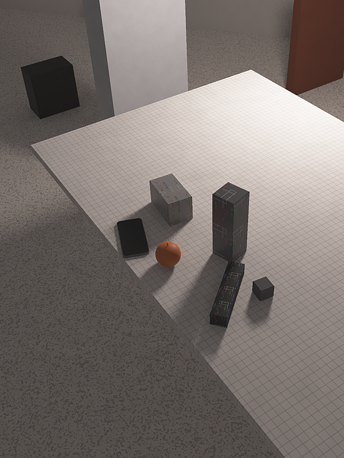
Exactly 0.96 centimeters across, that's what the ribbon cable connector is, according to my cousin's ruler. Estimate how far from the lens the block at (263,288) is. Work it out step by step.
Actual span ≈ 5.4 cm
Edges: (253, 292), (273, 285)
Apparent span = sqrt((273 - 253)^2 + (292 - 285)^2) = 21 px
Focal length ≈ 560 px
Distance from the camera = focal length * actual span / apparent span = 560 * 5.4 / 21 = 144.0 cm
